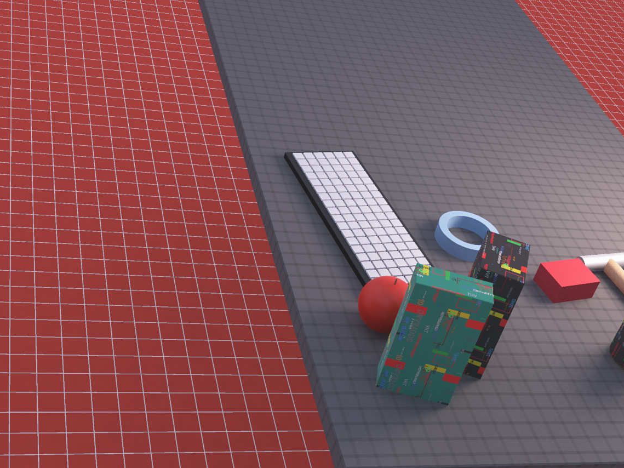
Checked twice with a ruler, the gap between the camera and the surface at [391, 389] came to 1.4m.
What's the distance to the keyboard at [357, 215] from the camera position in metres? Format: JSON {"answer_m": 1.69}
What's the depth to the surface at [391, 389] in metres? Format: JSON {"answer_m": 1.4}
